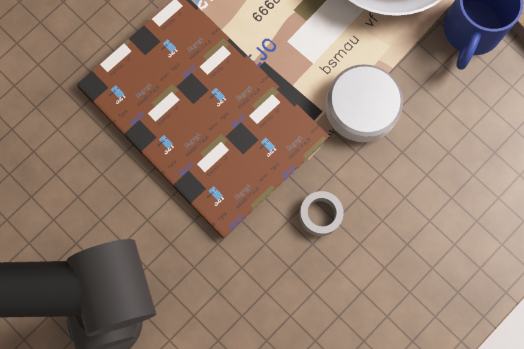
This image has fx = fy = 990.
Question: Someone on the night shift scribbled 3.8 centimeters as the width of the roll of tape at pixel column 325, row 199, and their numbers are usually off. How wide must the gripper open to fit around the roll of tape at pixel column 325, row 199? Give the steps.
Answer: Depth ≈ 108.9 cm
Endpoints: (305, 198), (336, 228)
Size in pixels = √((336 − 305)² + (228 − 198)²) = 43 px
Real size = depth × size in pixels ÷ focal length = 108.9 × 43 ÷ 990 = 4.7 cm
